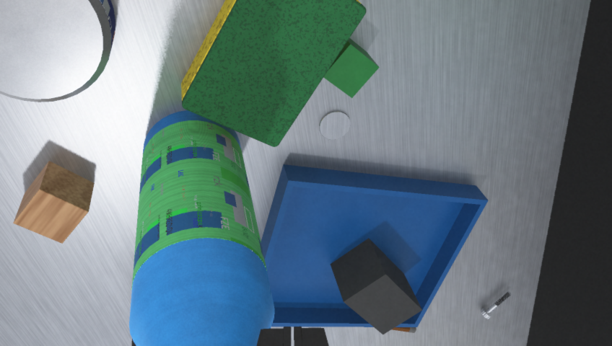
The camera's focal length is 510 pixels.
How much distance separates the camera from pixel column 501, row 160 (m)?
The depth is 0.445m.
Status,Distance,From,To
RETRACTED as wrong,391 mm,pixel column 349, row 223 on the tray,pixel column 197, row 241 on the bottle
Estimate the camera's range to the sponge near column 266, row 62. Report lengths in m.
Depth: 0.313m.
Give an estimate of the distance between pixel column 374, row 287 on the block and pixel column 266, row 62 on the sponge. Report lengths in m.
0.218m or so.
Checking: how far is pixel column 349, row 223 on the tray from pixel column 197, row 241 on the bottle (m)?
Around 0.218m.
